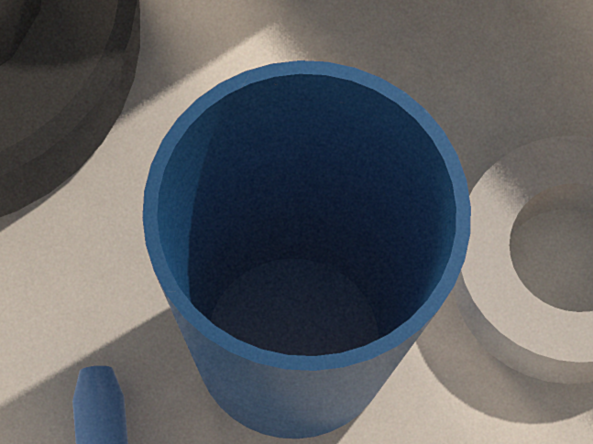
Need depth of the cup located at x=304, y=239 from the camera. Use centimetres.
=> 58.4 cm.
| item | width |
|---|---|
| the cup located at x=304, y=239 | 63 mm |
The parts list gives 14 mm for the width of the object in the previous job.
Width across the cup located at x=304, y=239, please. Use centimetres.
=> 6.3 cm.
